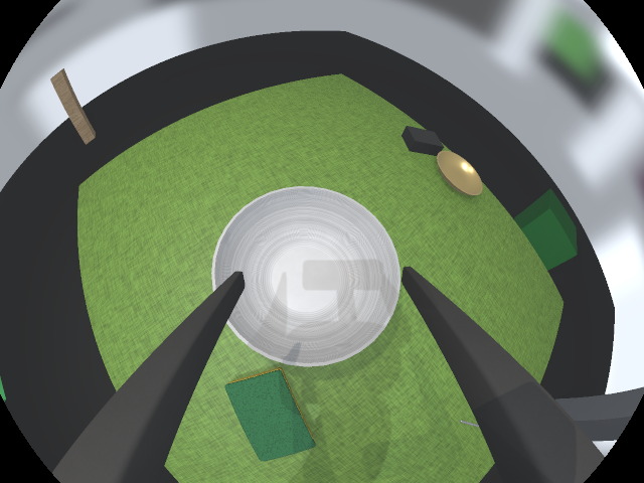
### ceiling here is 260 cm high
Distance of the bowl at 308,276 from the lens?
About 24.4 cm

